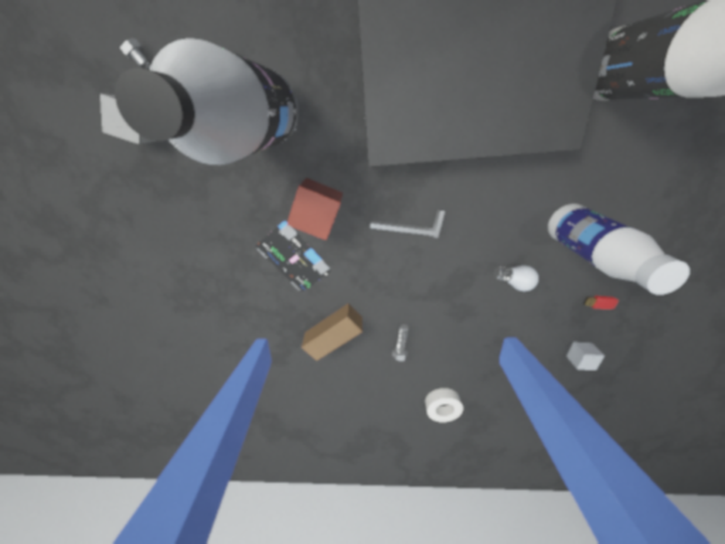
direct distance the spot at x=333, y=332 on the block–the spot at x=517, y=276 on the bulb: 9.5 inches
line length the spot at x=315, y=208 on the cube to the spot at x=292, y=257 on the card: 3.8 inches
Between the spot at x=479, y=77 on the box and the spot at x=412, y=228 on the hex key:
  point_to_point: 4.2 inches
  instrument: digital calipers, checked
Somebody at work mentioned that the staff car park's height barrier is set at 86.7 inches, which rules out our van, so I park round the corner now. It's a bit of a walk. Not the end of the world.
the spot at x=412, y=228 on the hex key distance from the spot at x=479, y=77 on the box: 4.2 inches
